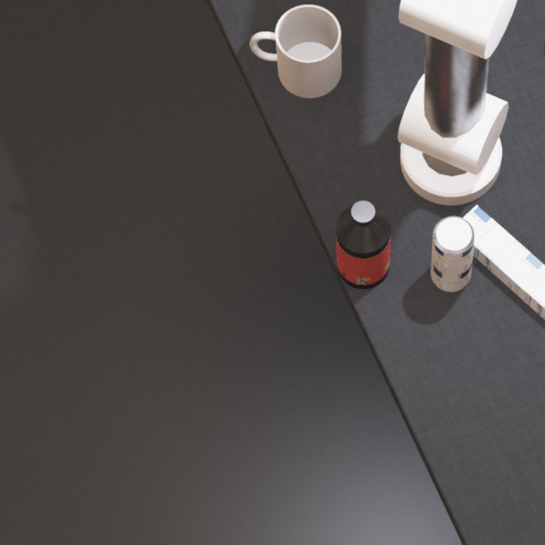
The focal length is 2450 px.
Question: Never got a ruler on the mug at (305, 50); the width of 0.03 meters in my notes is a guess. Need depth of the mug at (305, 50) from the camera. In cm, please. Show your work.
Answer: Actual size ~ 10.2 cm
Edge pixels: (278, 73), (340, 29)
Size in pixels = sqrt((340 - 278)**2 + (73 - 29)**2) = 76 px
Depth = focal length * actual size / size in pixels = 2450 * 10.2 / 76 = 328.8 cm
